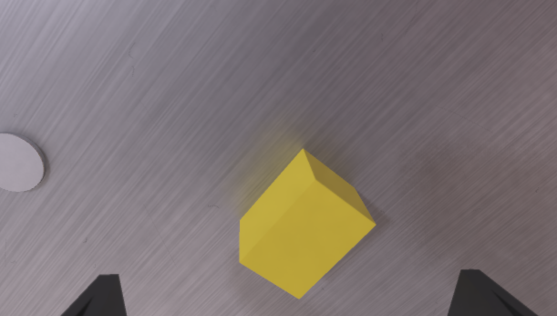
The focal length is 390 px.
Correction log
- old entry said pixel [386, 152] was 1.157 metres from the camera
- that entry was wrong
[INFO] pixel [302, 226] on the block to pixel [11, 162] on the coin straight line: 0.097 metres
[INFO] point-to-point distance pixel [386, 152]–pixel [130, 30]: 0.091 metres
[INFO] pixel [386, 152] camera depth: 0.138 metres
